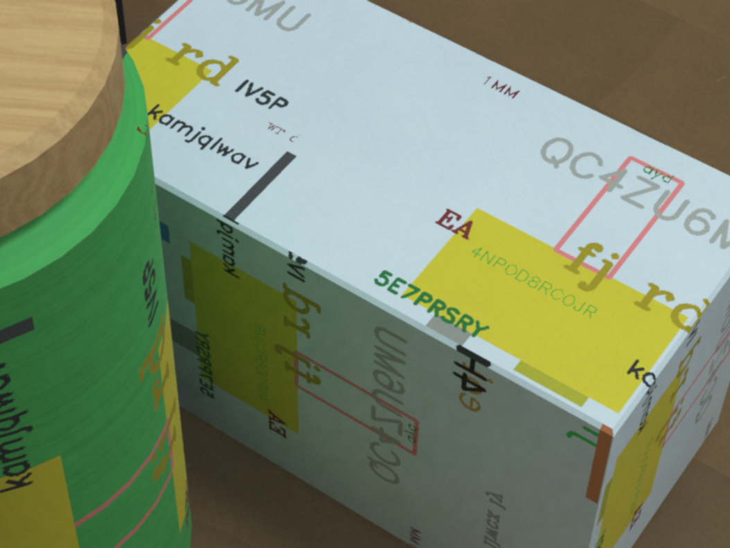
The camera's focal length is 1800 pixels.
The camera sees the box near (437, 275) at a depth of 32.2cm.
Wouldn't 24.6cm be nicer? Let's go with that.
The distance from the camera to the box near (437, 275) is 32.2cm.
